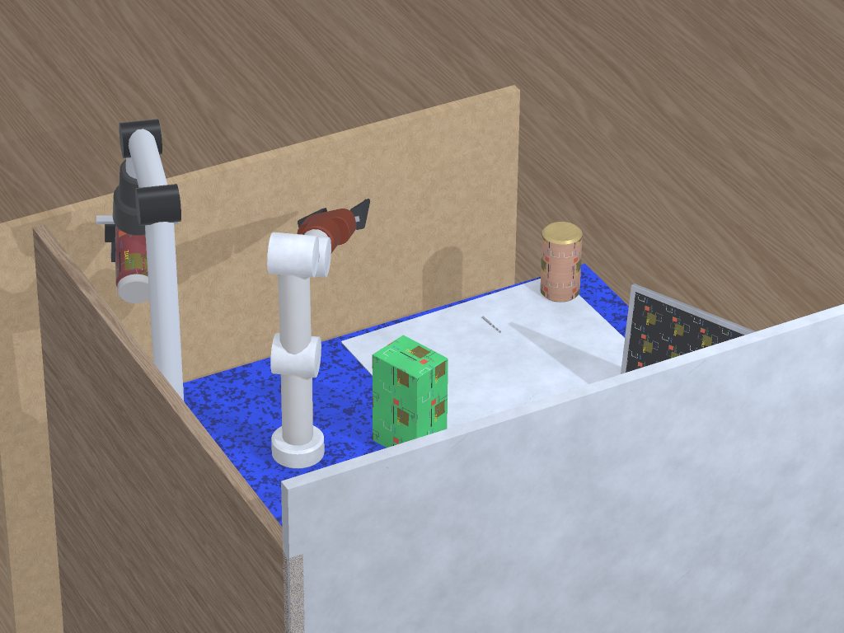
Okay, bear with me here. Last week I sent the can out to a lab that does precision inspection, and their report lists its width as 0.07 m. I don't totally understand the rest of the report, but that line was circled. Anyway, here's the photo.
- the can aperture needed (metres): 0.07
